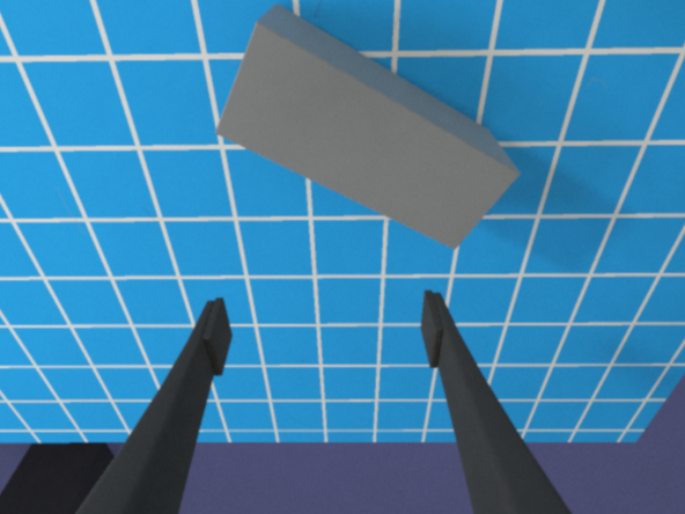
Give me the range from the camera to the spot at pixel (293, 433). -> 35.1 cm.
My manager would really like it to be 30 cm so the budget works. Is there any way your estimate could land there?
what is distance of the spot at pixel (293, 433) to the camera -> 35.1 cm.
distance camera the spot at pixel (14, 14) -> 17.2 cm.
